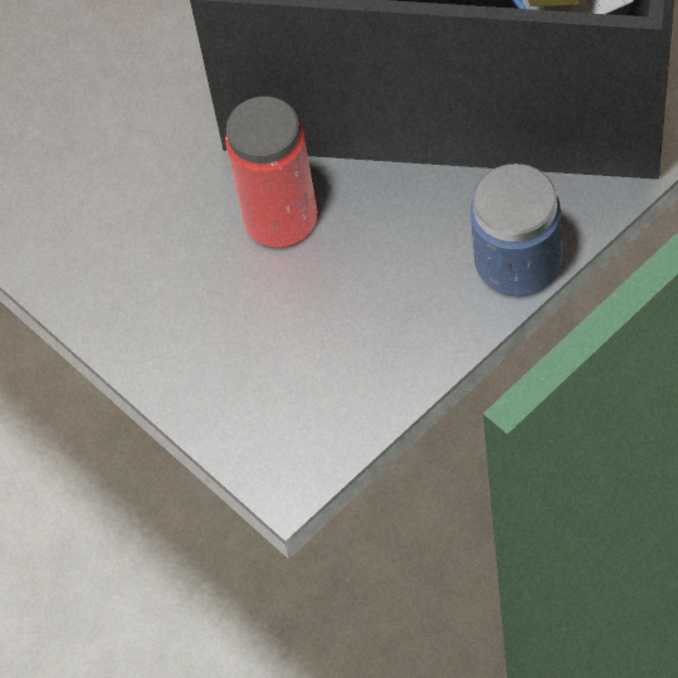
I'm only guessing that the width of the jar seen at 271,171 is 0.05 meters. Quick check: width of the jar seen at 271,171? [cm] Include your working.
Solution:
Depth: about 227.7 cm
Edge pixels: (233, 178), (308, 164)
Span in the image = sqrt((308 - 233)^2 + (178 - 164)^2) = 76 px
Focal length: about 2780 px
Real span = depth * span in the image / focal length = 227.7 * 76 / 2780 = 6.2 cm
